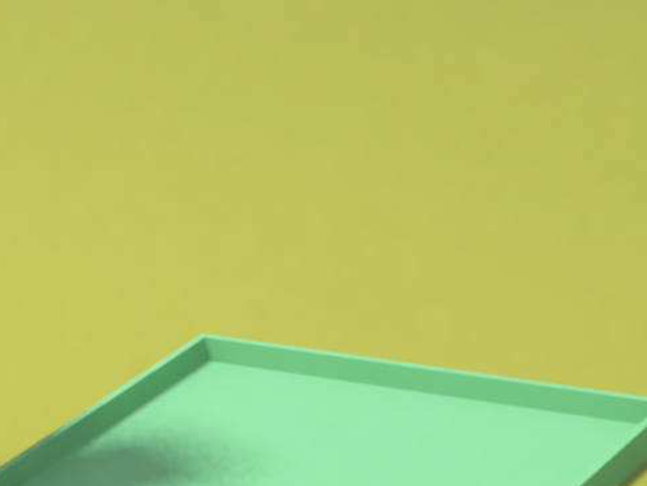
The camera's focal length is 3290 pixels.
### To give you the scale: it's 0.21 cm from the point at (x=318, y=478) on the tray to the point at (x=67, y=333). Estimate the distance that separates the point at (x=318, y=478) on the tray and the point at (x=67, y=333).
I think there's been a mix-up: it looks like 0.21 m, not 0.21 cm.

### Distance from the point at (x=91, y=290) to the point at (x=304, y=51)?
0.39 m.

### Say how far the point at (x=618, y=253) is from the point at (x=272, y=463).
0.28 m.

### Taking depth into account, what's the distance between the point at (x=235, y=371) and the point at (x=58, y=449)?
0.11 m.

